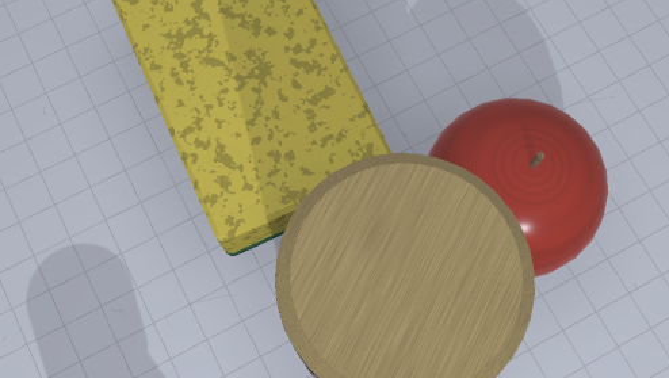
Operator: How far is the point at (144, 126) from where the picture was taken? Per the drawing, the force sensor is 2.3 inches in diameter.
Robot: 13.2 inches.
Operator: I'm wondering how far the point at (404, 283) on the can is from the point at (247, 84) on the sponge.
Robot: 5.3 inches.
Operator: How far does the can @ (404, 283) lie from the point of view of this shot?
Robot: 7.8 inches.
